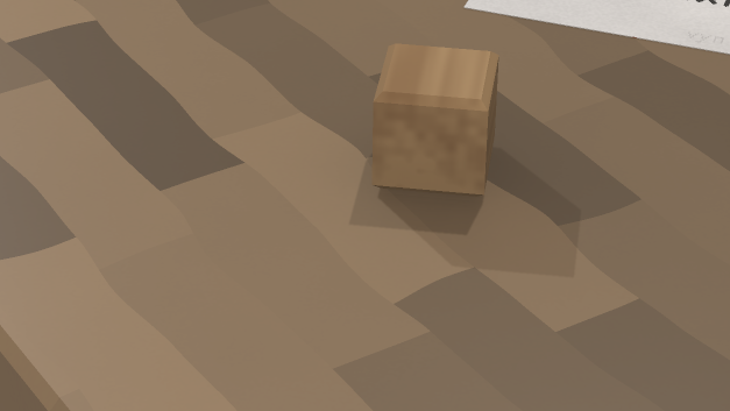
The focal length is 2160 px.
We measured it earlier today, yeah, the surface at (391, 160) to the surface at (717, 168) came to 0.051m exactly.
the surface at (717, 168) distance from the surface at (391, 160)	0.051m
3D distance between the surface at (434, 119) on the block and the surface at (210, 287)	0.042m
